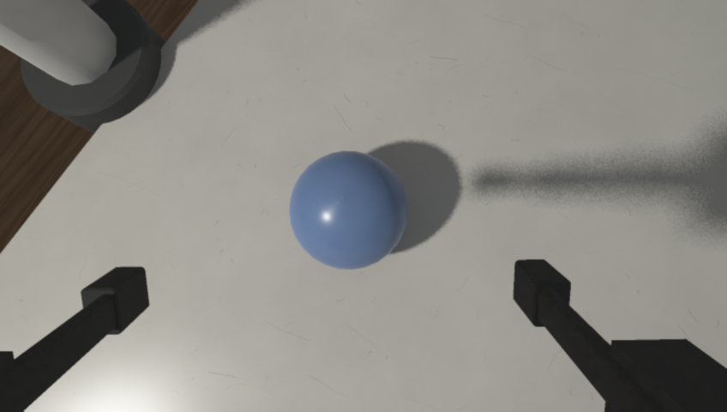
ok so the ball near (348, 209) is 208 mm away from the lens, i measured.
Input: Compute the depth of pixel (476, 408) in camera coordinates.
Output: The camera is 243 mm from pixel (476, 408).
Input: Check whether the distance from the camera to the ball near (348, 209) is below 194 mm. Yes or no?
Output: no
